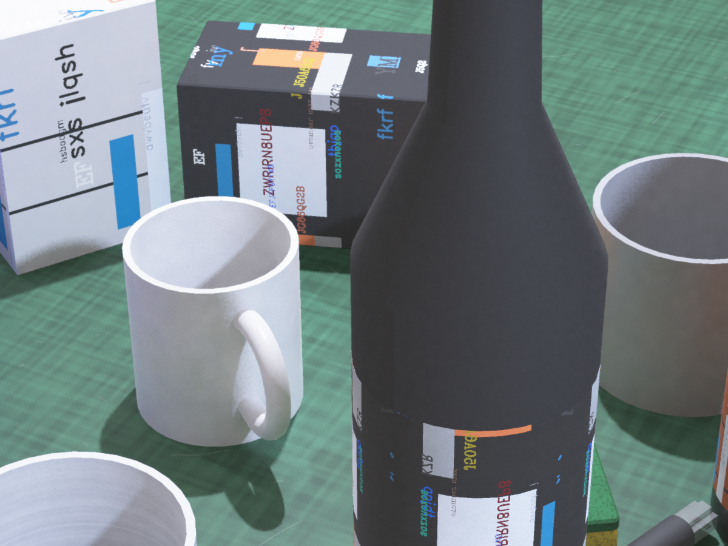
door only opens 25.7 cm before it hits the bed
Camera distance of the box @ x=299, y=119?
84.8 cm
